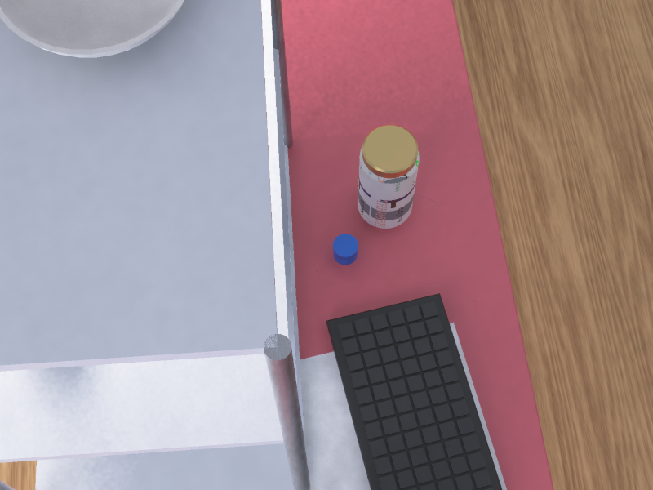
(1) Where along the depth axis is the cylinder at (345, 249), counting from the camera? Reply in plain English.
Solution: Maybe 114.1 centimetres.
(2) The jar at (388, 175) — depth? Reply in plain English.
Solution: That's 105.7 centimetres.
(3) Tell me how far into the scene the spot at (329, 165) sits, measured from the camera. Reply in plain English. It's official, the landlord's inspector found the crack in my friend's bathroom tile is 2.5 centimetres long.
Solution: Depth: 121.1 centimetres.
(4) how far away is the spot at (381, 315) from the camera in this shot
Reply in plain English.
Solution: It's roughly 111.6 centimetres from the lens.
